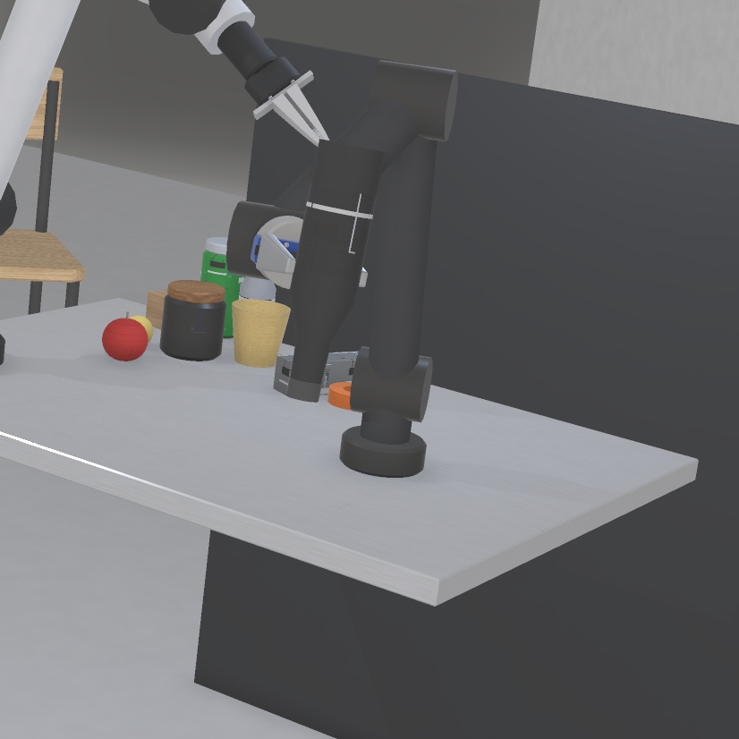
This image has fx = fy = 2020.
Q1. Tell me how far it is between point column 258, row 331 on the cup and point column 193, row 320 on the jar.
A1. Straight-line distance, point column 258, row 331 on the cup to point column 193, row 320 on the jar: 0.09 m.

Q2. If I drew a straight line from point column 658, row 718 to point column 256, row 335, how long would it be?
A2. Measured point to point, point column 658, row 718 and point column 256, row 335 are 0.87 m apart.

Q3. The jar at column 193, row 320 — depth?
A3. The camera is separated from the jar at column 193, row 320 by 2.72 m.

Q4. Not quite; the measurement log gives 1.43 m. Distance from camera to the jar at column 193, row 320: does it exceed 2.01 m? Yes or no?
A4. No

